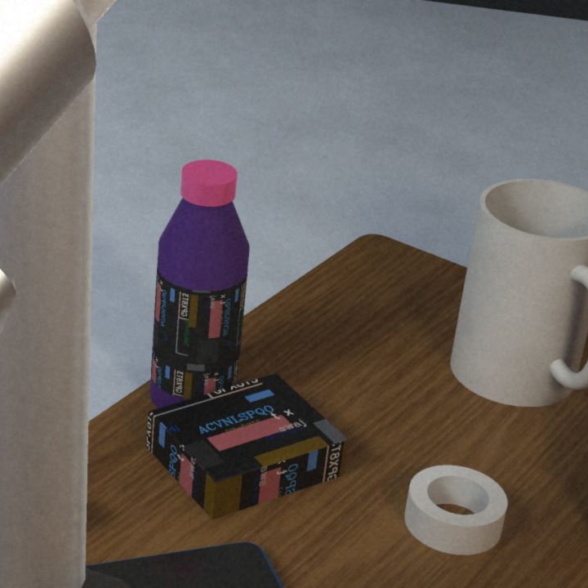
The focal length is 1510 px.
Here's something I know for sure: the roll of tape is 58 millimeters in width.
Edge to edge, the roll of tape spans 58 millimeters.
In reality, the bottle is 58 millimeters wide.
